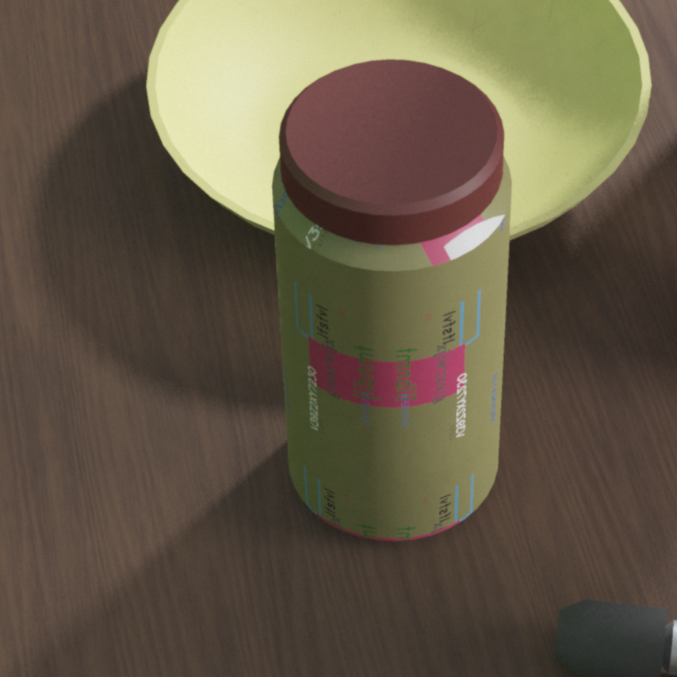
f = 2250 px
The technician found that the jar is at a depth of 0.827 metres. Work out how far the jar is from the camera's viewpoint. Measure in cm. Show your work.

Distance from the camera = 82.7 cm (from the question)
So the depth is 82.7 cm.
